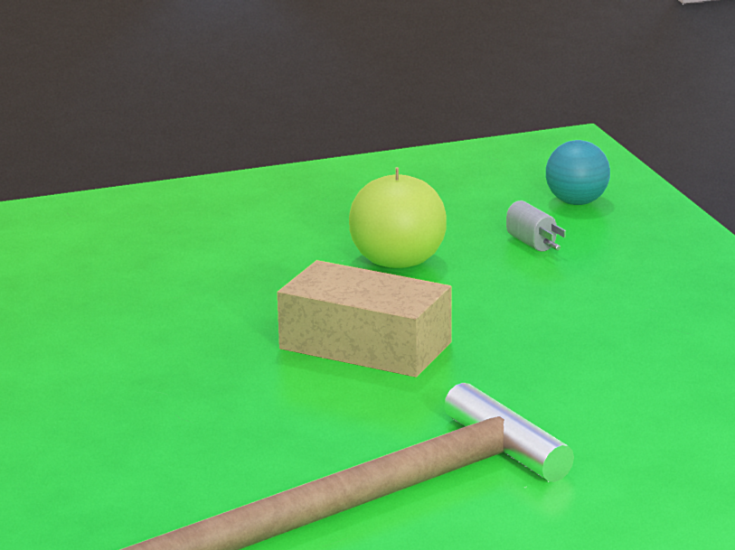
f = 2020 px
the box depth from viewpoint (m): 1.47
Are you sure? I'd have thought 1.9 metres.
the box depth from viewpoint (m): 1.47
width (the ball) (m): 0.05
